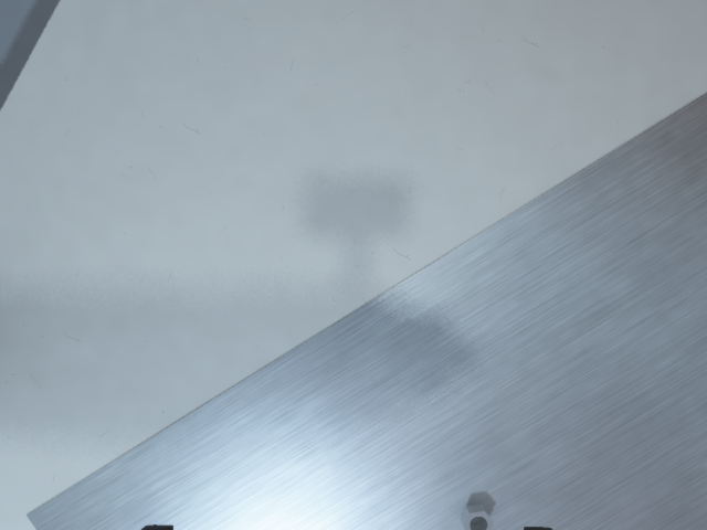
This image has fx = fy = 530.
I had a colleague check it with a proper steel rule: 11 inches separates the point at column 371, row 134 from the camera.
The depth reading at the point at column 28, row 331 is 11 inches.
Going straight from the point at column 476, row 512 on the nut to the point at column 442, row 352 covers 4 inches.
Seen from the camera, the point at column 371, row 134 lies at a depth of 11 inches.
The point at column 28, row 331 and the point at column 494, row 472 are 11 inches apart.
